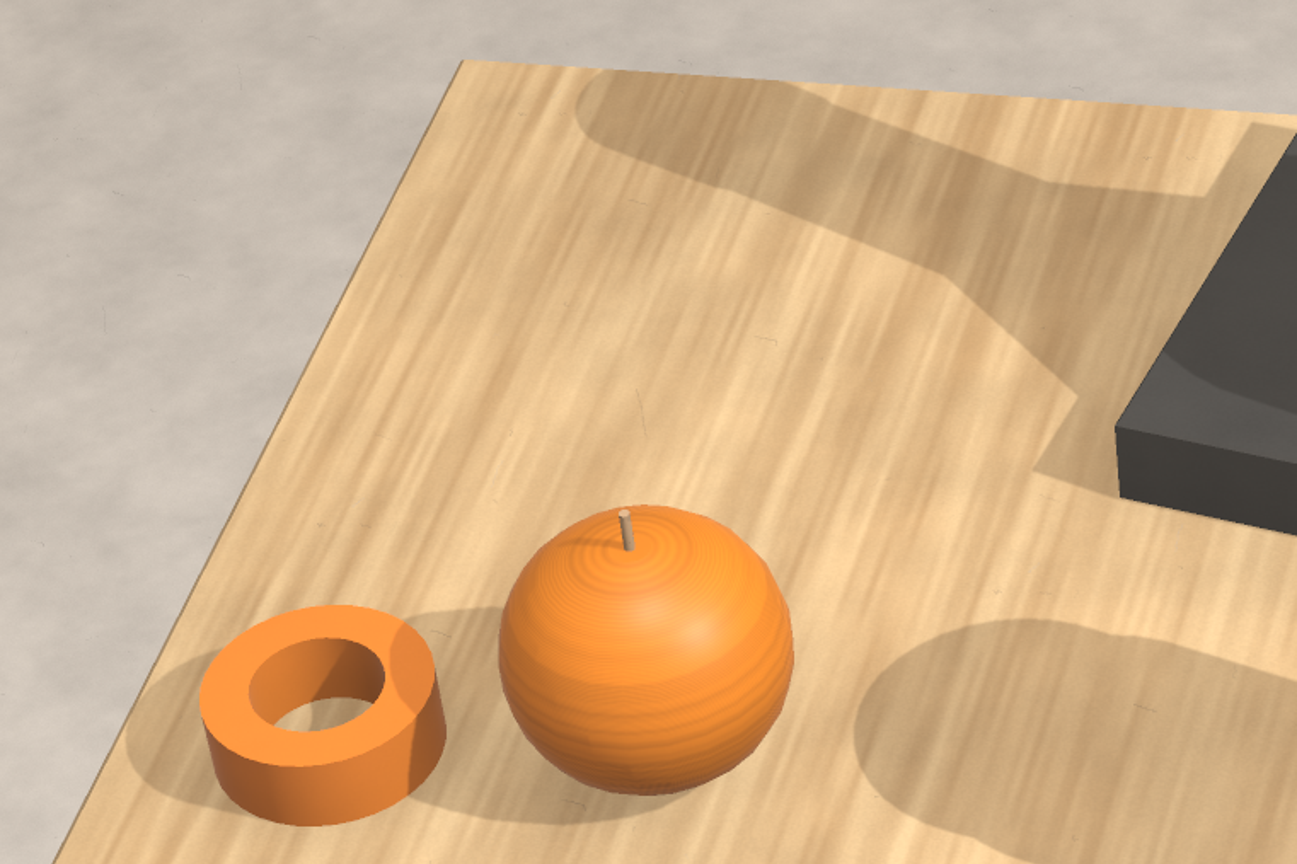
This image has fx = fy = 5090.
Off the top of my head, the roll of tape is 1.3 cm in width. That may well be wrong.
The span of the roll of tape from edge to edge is 5.4 cm.
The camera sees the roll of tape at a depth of 115.4 cm.
